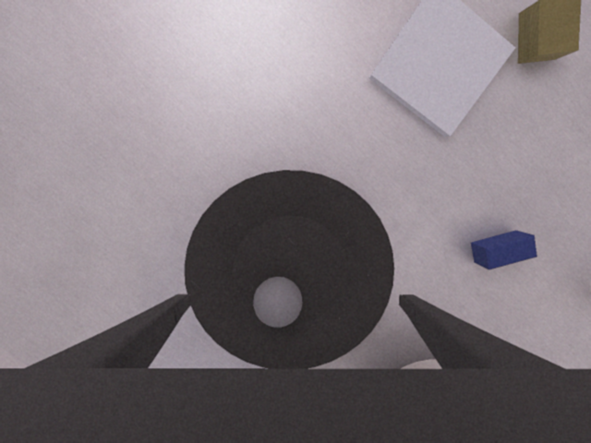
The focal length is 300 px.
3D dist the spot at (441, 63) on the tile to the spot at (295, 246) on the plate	19 cm.
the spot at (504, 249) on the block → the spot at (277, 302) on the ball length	19.4 cm.
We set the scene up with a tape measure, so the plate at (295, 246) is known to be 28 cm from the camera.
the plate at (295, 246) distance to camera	28 cm.
